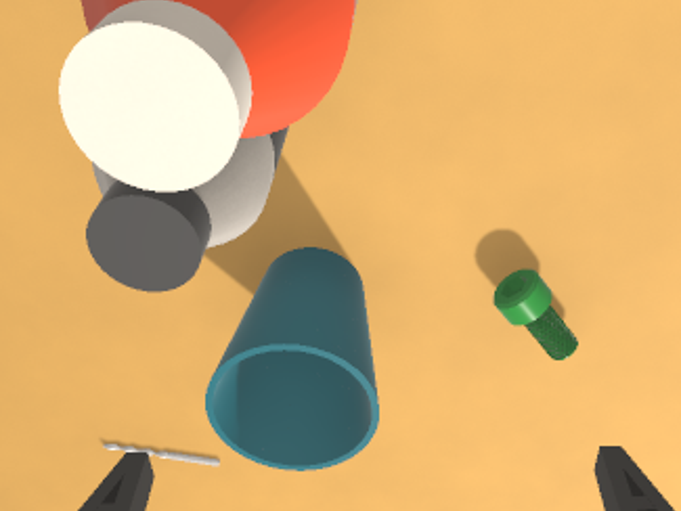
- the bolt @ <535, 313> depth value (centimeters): 35.2
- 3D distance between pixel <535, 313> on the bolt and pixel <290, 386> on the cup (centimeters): 11.7
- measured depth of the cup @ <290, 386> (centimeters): 36.3
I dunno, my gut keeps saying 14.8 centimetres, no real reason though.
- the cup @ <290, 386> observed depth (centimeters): 36.3
